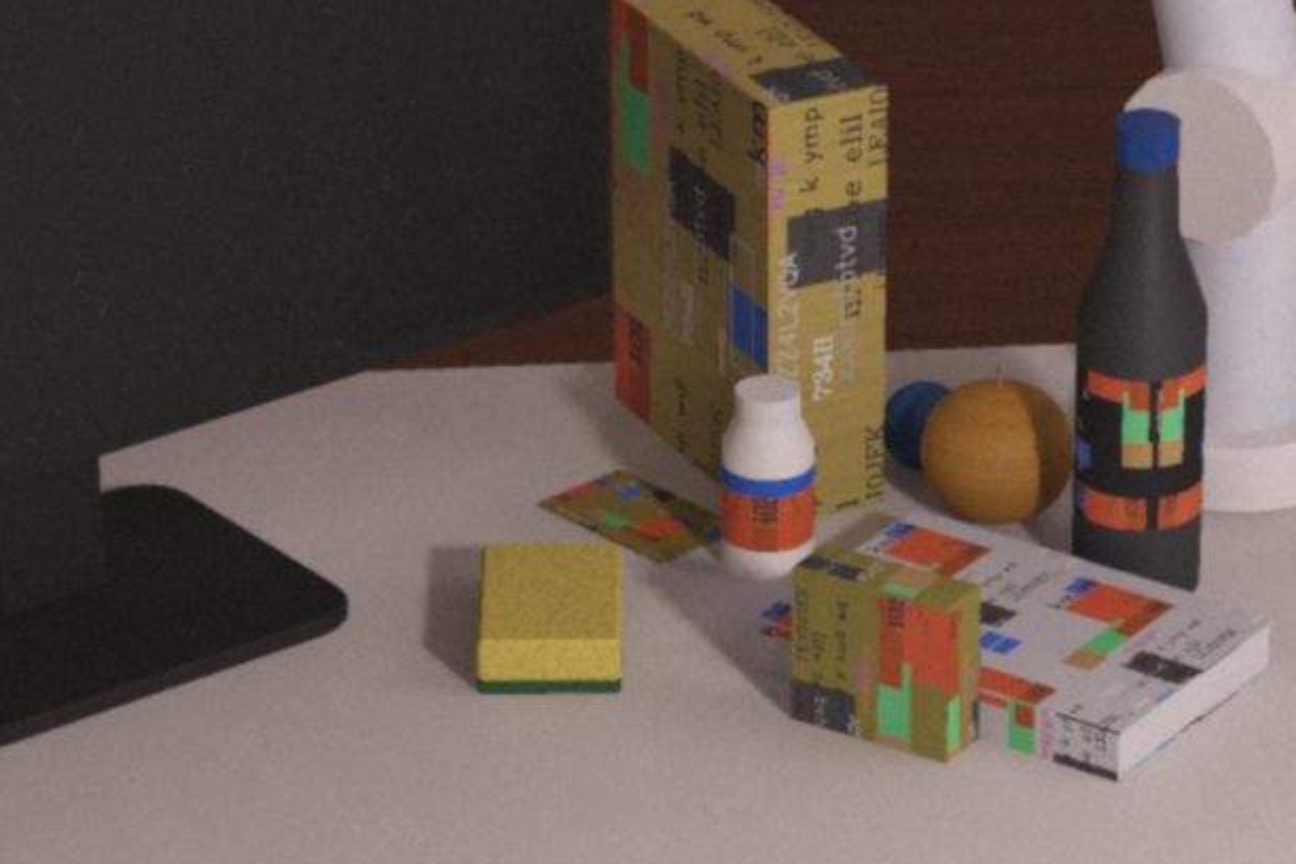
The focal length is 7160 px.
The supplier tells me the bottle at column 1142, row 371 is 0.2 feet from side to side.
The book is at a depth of 10.9 feet.
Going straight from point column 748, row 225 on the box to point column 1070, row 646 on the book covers 0.9 feet.
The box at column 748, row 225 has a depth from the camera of 11.3 feet.
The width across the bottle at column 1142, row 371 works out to 0.2 feet.
